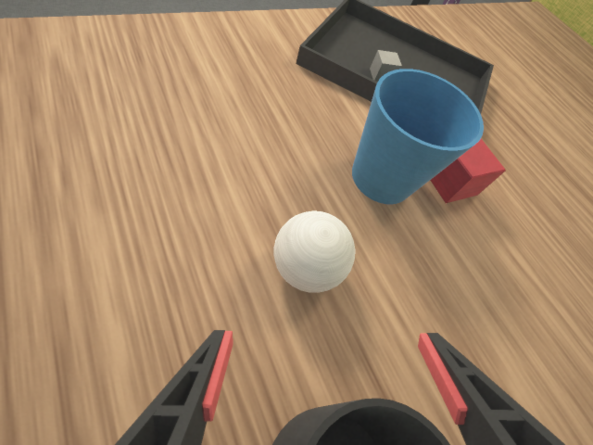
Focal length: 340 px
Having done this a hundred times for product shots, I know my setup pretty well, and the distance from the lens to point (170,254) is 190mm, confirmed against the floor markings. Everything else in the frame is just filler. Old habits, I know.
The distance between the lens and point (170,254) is 190mm.
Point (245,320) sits 180mm from the camera.
